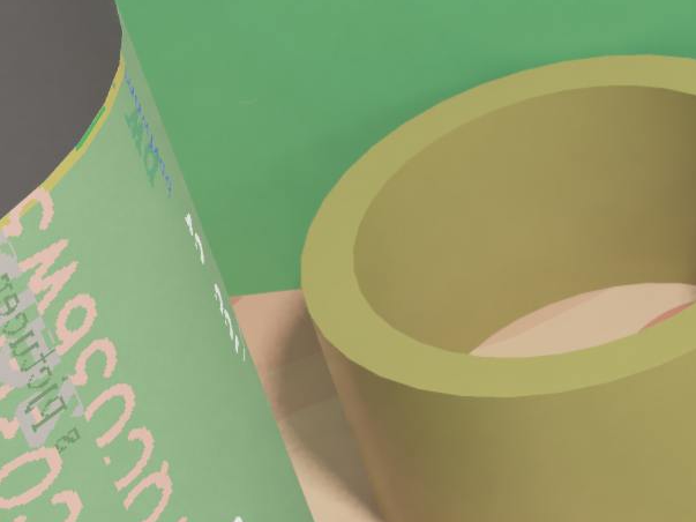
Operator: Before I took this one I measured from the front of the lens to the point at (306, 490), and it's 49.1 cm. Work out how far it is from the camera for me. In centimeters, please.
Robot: 49.1 cm
